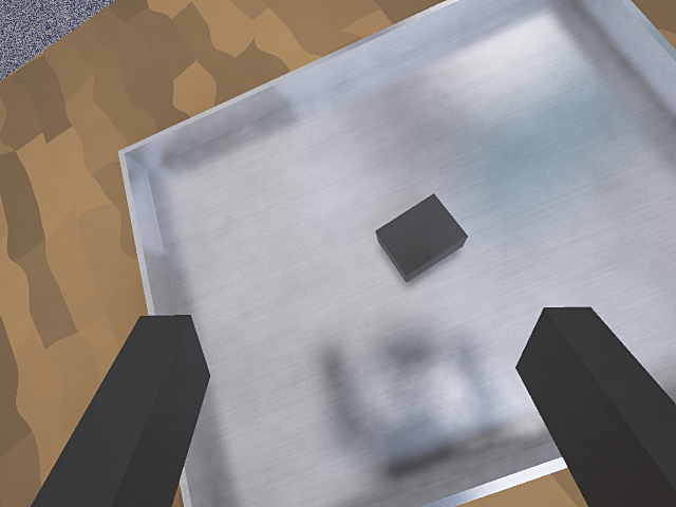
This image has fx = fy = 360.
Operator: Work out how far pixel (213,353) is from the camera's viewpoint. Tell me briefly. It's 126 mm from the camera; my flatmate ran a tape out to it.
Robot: According to the information above, 126 mm.
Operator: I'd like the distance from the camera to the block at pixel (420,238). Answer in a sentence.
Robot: The camera is 111 mm from the block at pixel (420,238).
